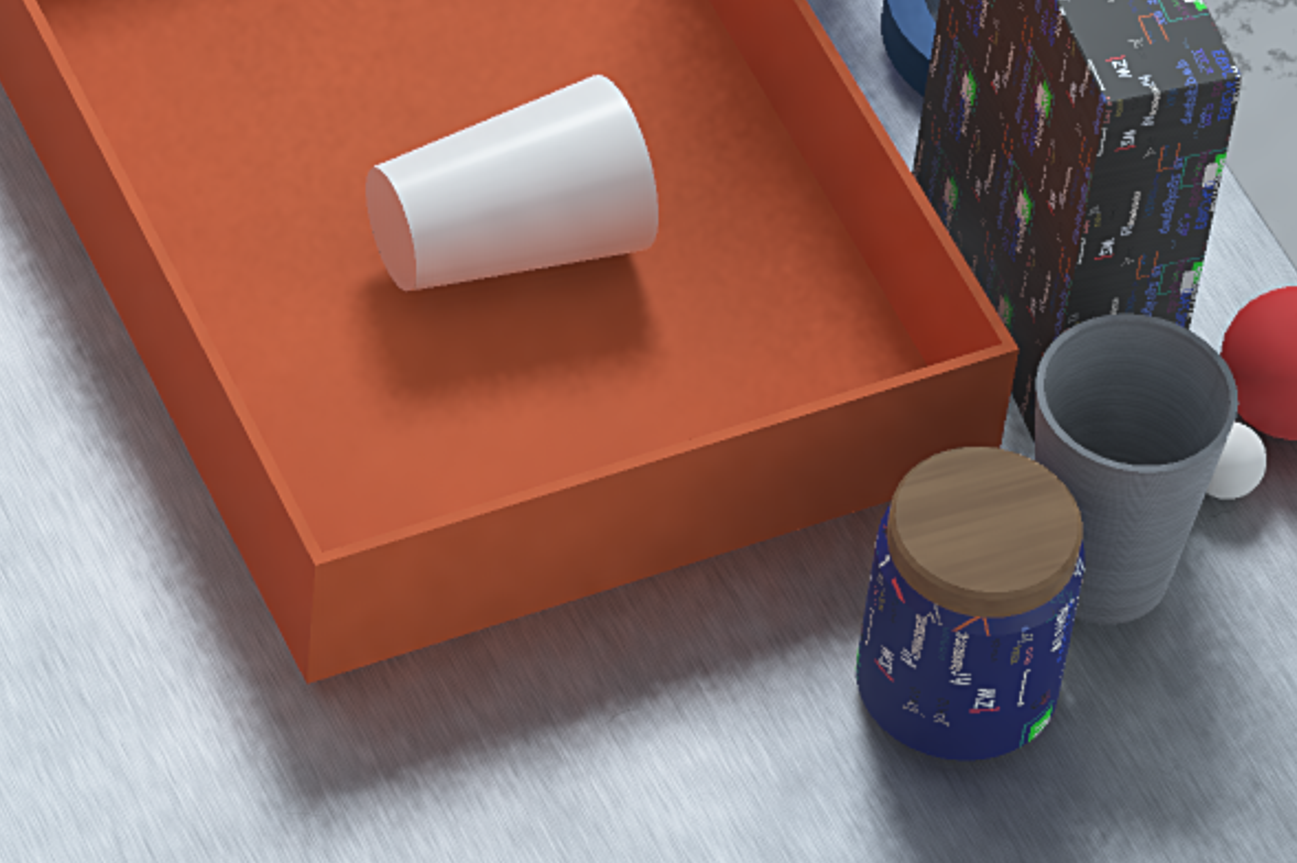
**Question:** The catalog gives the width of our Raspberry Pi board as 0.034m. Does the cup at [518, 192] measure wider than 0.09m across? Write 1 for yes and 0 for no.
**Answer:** 0

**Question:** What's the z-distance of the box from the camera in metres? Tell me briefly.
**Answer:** Approximately 2.71m.

